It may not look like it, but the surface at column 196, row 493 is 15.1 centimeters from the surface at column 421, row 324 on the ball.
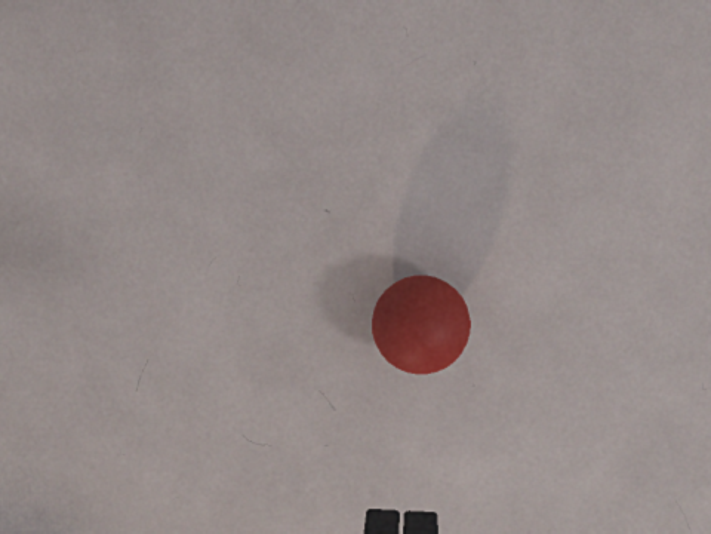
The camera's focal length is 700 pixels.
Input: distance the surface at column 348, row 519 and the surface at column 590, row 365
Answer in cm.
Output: 13.5 centimeters
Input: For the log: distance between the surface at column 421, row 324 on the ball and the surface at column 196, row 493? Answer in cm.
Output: 15.1 centimeters
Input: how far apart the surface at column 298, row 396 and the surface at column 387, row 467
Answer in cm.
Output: 5.4 centimeters
